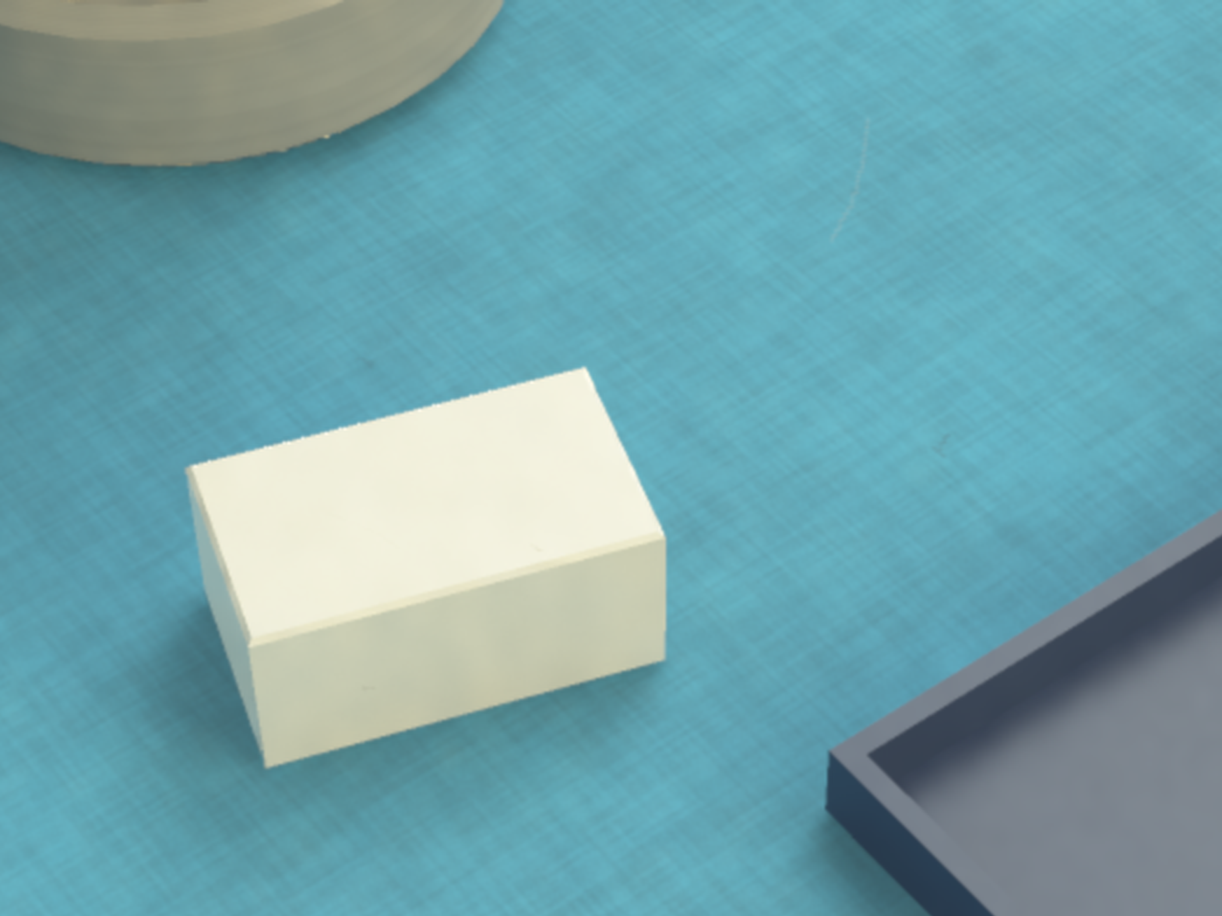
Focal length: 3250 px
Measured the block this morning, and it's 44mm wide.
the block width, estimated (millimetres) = 44
